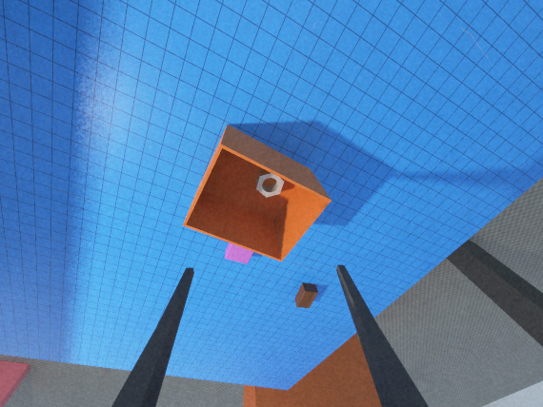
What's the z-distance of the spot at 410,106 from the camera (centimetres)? 26.6 cm, roughly.
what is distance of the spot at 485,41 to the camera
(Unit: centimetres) The depth is 24 cm.
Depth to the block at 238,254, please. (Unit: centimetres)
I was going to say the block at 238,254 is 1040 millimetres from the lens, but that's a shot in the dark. Roughly 33.3 cm.
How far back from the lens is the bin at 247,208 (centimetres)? Approximately 31.2 cm.
